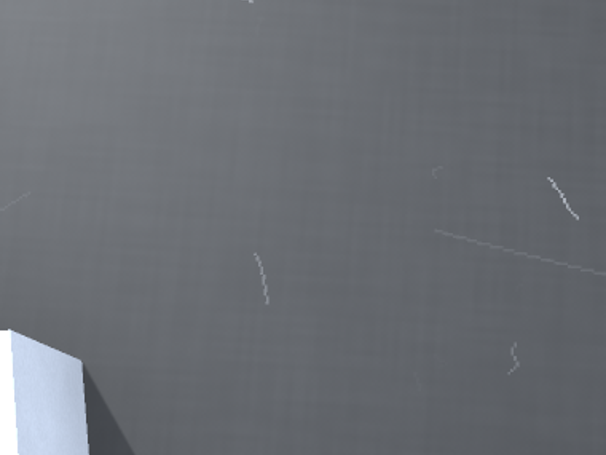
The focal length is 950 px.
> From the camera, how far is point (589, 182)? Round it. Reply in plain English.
In camera coordinates, point (589, 182) has a depth of 9 in.
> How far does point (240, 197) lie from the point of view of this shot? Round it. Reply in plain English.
The depth at point (240, 197) is 9 in.
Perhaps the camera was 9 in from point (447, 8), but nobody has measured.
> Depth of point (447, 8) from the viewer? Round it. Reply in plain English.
The distance between the lens and point (447, 8) is 10 in.
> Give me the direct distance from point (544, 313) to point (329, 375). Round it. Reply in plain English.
In the real scene, point (544, 313) and point (329, 375) are separated by 2 in, point to point.
